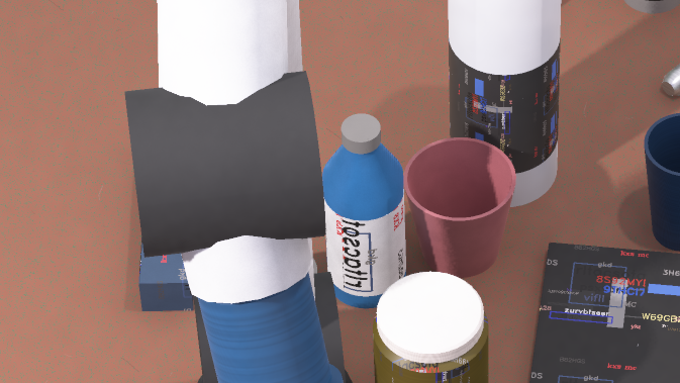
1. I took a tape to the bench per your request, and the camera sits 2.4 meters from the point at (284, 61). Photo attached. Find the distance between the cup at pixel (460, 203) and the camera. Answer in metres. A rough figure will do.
About 3.4 meters
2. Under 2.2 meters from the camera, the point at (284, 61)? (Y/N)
N
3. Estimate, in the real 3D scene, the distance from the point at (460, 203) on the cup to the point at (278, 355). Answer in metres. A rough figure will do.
About 1 meter
